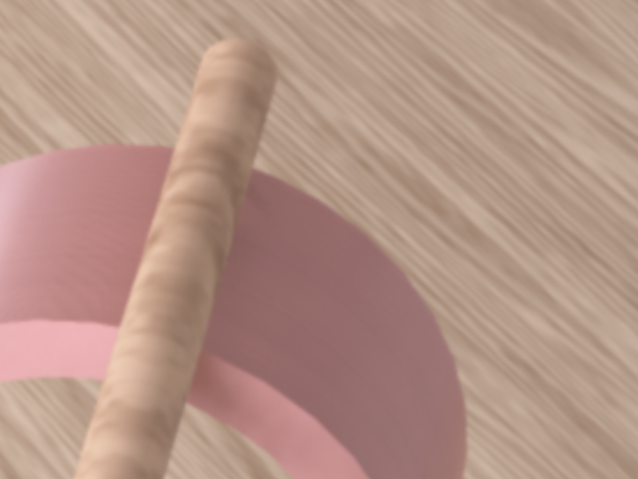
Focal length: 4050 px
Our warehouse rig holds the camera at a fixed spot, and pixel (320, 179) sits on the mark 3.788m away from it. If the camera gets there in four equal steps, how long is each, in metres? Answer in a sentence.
Going by the figure you gave, it's 0.947m.
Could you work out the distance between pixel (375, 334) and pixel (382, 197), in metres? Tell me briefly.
Straight-line distance, pixel (375, 334) to pixel (382, 197): 3.004m.
